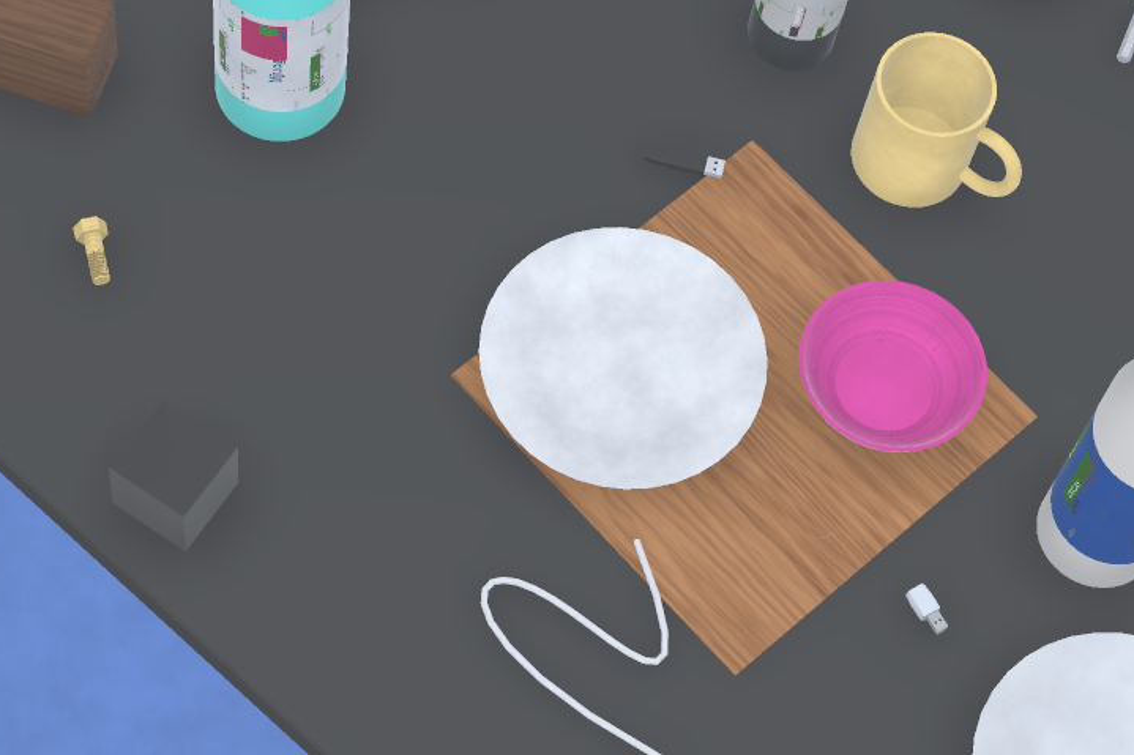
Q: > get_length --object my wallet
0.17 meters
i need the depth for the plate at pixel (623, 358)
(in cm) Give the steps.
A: True size ≈ 18.3 cm
Edge pixels: (480, 357), (765, 357)
Size in pixels = 765 − 480 = 285 px
Focal length ≈ 3110 px
Depth = focal length × true size / size in pixels = 3110 × 18.3 / 285 = 199.7 cm
